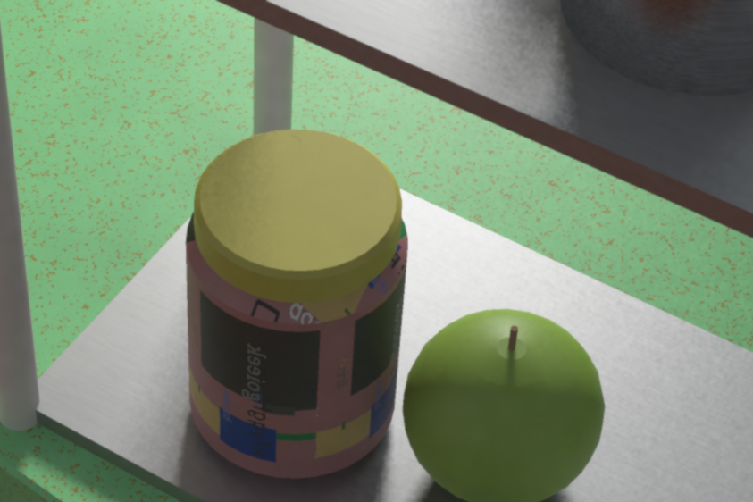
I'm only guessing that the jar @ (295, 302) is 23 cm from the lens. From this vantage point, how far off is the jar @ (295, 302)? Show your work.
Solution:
Actual size ≈ 12.2 cm
Edges: (297, 129), (297, 478)
Apparent size = 478 - 129 = 349 px
Focal length ≈ 2250 px
Depth = focal length · actual size / apparent size = 2250 · 12.2 / 349 = 78.7 cm
